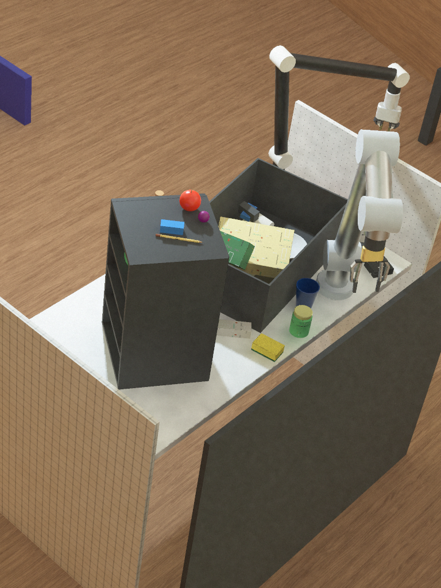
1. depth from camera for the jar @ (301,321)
around 13.8 feet
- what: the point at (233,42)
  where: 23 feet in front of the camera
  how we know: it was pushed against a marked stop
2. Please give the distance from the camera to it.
23 feet
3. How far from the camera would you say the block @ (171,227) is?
around 11.5 feet
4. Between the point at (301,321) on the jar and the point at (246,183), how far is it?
around 2.1 feet
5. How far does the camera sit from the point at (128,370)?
around 12.1 feet
